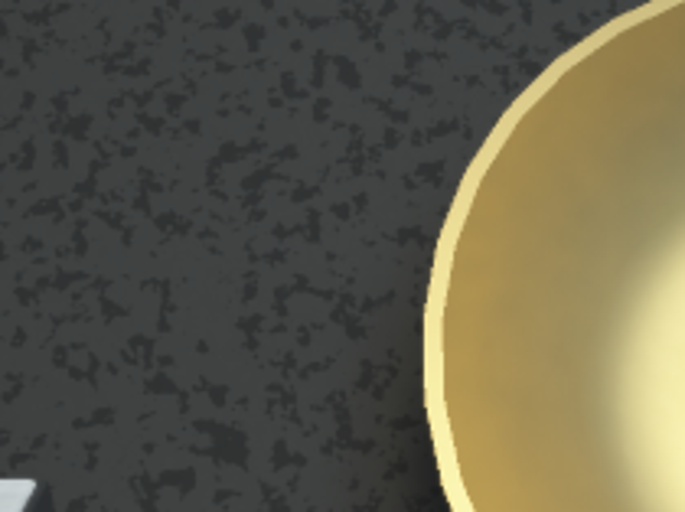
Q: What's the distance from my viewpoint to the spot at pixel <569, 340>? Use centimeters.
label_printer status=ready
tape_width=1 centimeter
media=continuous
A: About 26.2 centimeters
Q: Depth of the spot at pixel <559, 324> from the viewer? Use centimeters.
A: About 26.2 centimeters
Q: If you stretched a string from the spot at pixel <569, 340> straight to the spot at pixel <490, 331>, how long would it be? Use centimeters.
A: About 2 centimeters
